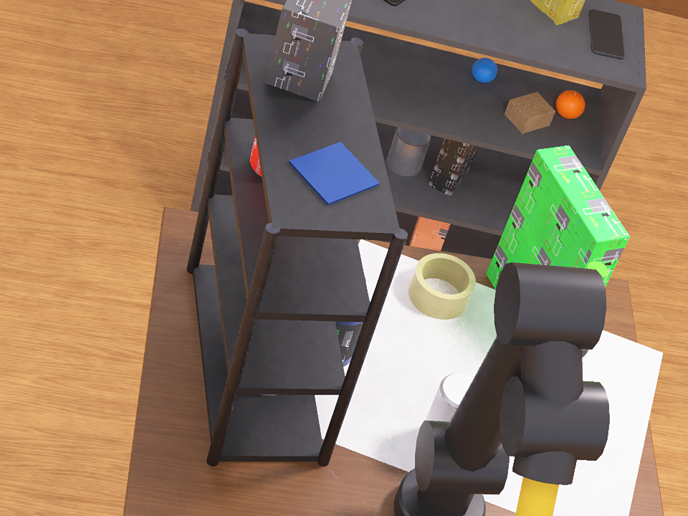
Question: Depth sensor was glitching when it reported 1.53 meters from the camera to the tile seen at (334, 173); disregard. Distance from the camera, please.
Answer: Estimated at 1.93 meters.

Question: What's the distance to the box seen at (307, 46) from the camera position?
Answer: About 1.96 meters.

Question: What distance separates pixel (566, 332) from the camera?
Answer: 1.78 meters from the camera.

